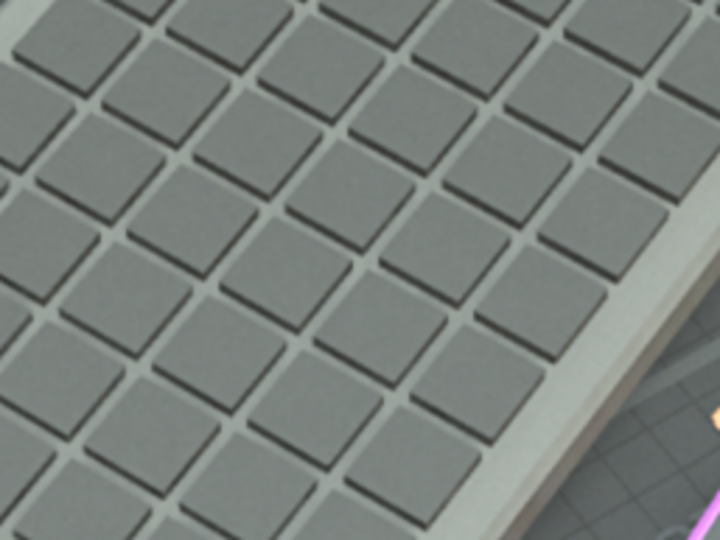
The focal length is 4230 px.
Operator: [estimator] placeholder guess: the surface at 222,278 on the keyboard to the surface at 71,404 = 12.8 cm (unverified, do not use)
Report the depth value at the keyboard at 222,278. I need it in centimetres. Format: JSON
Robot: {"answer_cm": 70}
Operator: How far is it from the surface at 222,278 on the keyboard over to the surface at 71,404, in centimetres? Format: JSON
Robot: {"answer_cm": 3.4}
